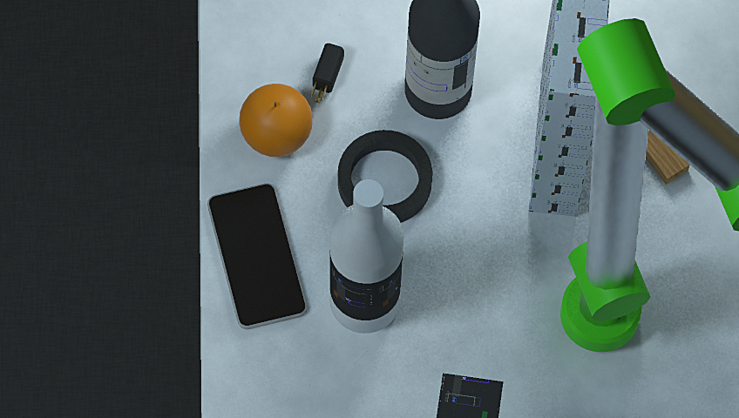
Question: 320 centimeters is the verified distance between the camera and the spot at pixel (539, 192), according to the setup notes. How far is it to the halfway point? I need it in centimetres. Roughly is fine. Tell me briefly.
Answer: It works out to 160 centimeters.

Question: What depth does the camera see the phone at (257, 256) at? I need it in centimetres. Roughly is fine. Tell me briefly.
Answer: It's 322 centimeters away.

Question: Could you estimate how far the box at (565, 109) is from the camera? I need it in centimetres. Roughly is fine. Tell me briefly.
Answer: The camera is 299 centimeters from the box at (565, 109).

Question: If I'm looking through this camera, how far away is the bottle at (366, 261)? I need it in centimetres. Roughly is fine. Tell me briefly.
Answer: 301 centimeters from the camera.

